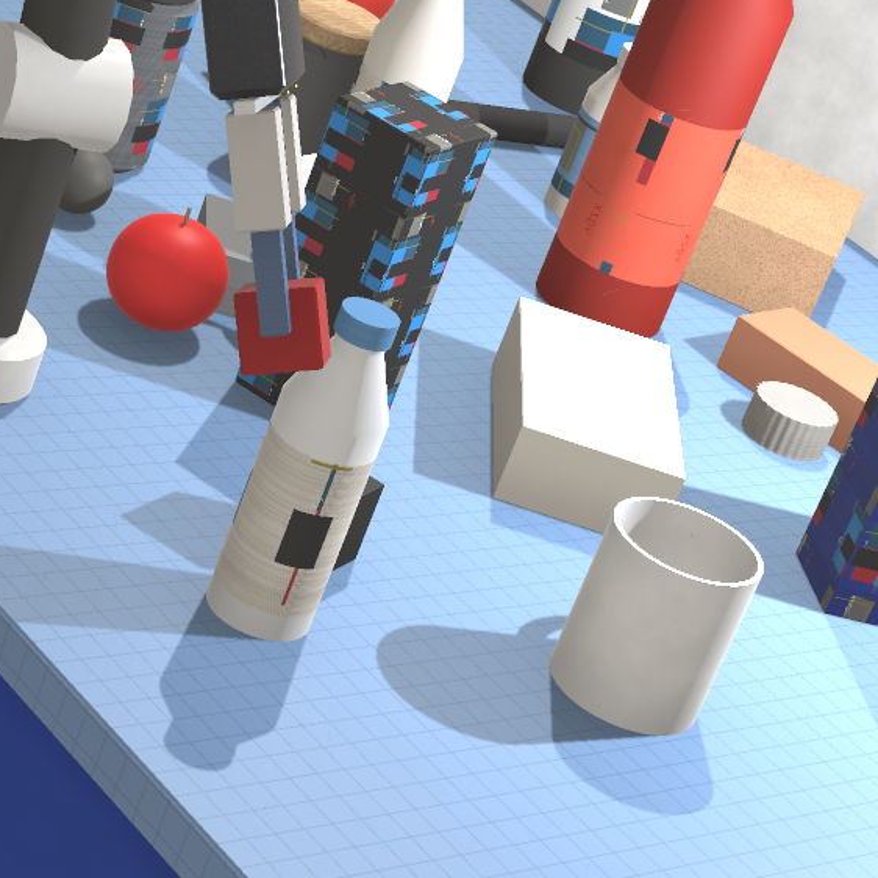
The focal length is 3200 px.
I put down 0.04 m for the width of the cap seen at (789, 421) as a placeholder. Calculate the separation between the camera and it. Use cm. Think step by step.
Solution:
Real size ≈ 5.4 cm
Edge pixels: (750, 404), (829, 439)
Apparent size = √((829 − 750)² + (439 − 404)²) = 86 px
Distance from the camera = focal length × real size / apparent size = 3200 × 5.4 / 86 = 200.9 cm
